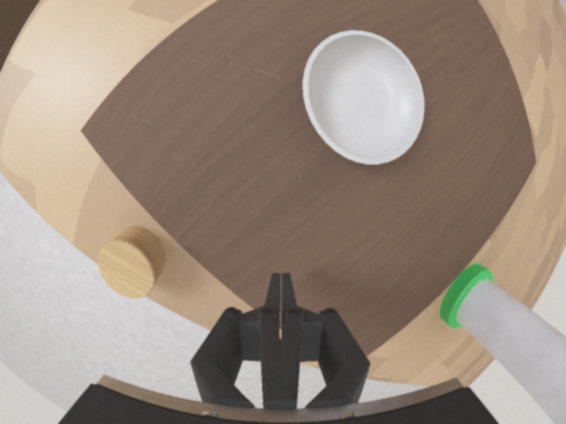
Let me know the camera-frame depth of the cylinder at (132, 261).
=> around 12.6 cm
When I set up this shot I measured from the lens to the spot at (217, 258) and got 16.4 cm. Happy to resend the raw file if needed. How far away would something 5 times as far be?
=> 82 cm
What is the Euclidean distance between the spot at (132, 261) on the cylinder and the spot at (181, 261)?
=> around 4.2 cm
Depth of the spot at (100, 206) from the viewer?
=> around 14 cm
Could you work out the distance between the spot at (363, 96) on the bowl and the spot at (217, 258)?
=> around 15.4 cm
